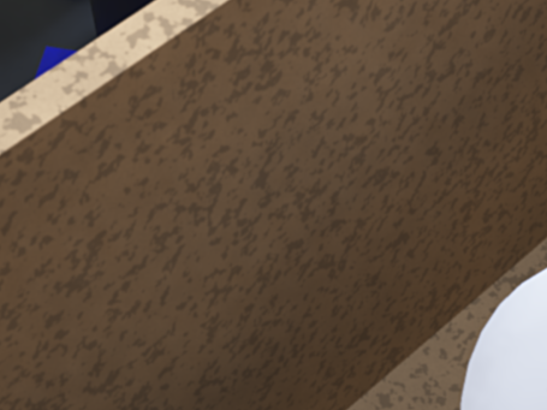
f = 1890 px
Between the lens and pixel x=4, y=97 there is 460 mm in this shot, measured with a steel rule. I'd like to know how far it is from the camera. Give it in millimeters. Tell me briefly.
Based on your figure, 460 mm.

